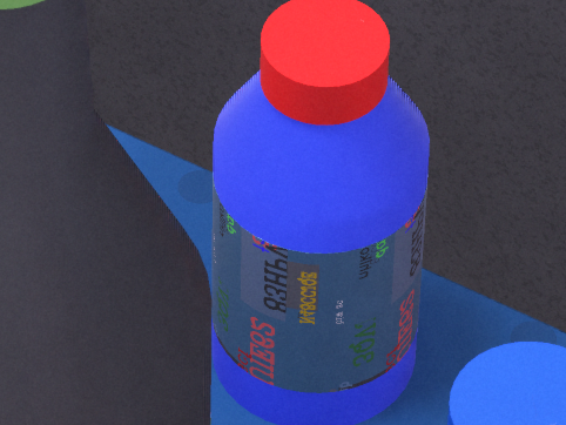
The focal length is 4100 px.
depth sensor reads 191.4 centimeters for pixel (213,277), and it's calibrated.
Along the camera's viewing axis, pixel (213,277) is 191.4 centimeters out.
